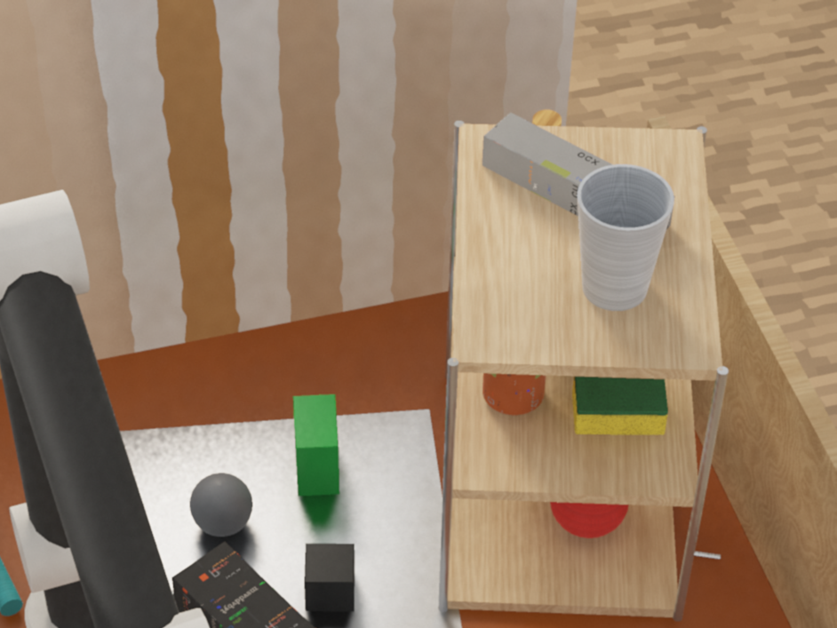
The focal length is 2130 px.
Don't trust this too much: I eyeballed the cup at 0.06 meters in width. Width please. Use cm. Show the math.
Distance ≈ 185.7 cm
Edges: (579, 237), (663, 237)
Span in the image = 663 - 579 = 84 px
Physical span = distance * span in the image / focal length = 185.7 * 84 / 2130 = 7.3 cm
